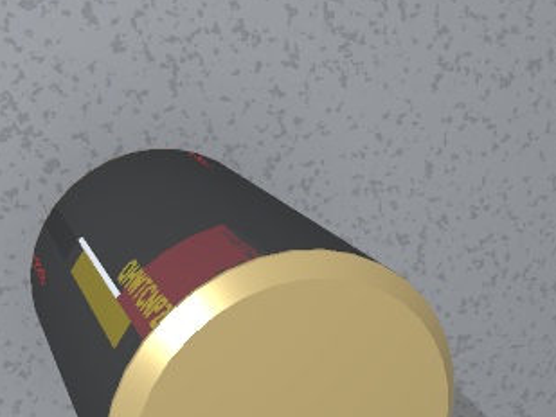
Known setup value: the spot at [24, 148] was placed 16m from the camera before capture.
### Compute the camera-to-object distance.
It looks closer to 0.245m, so I'd double-check that 16m.

